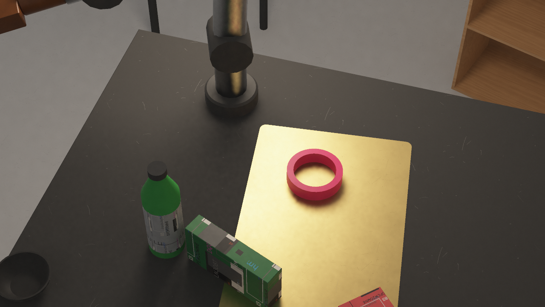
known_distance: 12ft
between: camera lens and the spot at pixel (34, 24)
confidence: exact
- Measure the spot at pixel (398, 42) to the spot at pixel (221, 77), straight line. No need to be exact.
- It comes to 6ft.
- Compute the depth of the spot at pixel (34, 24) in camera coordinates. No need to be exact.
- 12ft, going by the figure you gave.
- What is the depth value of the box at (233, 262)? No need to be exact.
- The camera is 5ft from the box at (233, 262).
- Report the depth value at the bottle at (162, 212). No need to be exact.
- 5ft.
